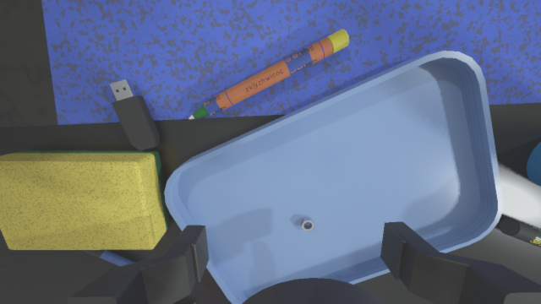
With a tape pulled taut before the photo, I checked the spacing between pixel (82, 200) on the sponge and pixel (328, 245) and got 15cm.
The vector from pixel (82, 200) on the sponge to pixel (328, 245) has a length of 15cm.
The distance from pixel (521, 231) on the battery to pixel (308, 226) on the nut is 13cm.
